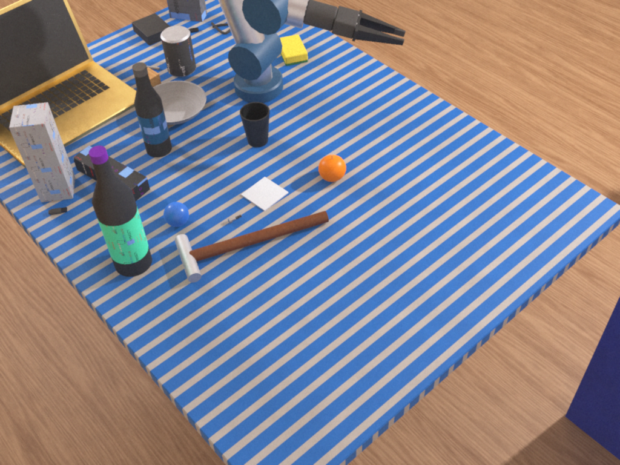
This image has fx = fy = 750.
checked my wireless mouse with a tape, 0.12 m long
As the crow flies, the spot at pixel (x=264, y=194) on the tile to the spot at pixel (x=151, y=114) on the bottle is 0.3 m.
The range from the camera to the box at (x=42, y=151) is 1.54 m.
